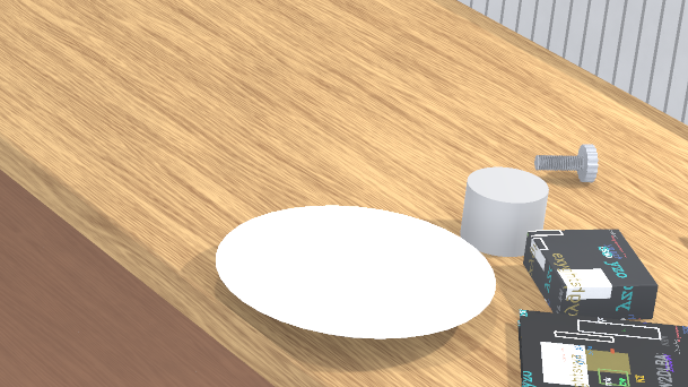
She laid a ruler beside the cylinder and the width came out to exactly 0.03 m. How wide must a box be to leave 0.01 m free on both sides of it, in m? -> That comes to 0.05 m.
